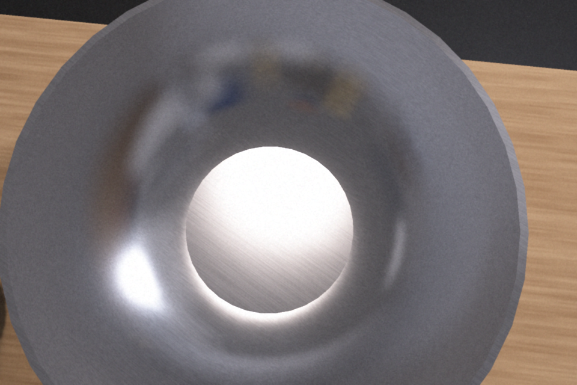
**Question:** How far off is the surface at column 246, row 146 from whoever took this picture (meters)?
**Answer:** approximately 0.236 metres

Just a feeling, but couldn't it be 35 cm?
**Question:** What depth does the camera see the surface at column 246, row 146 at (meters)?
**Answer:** approximately 0.236 metres

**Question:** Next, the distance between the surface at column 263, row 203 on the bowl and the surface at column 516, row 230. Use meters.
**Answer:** approximately 0.11 metres

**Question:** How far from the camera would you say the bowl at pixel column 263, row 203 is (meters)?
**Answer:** approximately 0.231 metres

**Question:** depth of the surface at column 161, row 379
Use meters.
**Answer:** approximately 0.193 metres

